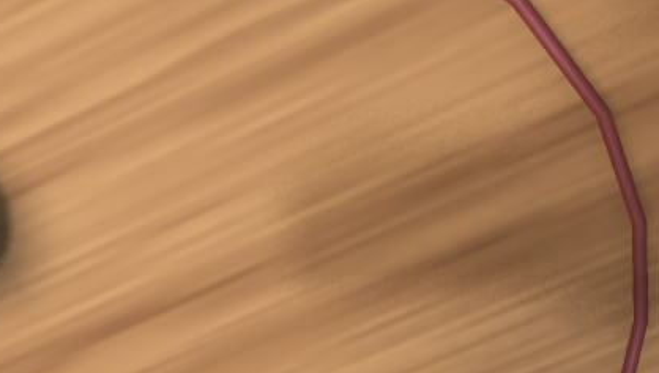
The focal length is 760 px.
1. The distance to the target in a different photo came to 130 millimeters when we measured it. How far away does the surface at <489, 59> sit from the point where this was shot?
Roughly 176 millimeters.
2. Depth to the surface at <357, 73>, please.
Roughly 179 millimeters.
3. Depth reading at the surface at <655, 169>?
Roughly 178 millimeters.
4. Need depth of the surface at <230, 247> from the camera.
Roughly 192 millimeters.
